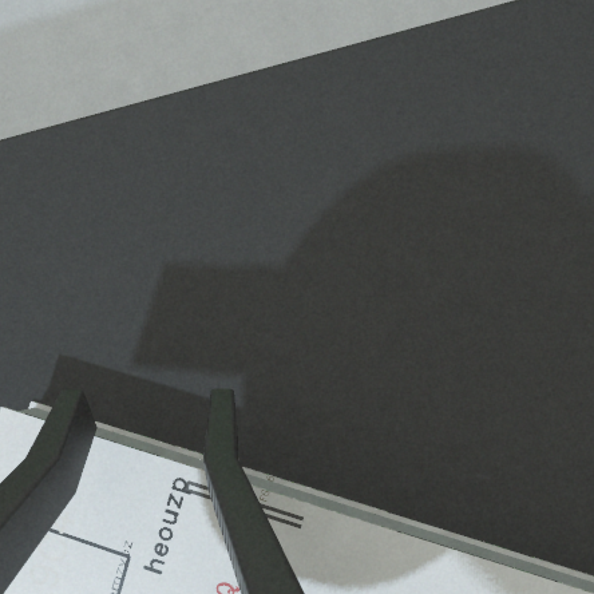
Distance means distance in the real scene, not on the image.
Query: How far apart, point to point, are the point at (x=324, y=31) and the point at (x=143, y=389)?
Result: Around 99.9 cm, point to point.
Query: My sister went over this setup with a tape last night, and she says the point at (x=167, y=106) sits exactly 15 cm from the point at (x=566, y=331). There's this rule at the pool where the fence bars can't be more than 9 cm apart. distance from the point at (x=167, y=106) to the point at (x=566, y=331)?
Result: 15 cm, going by the figure you gave.
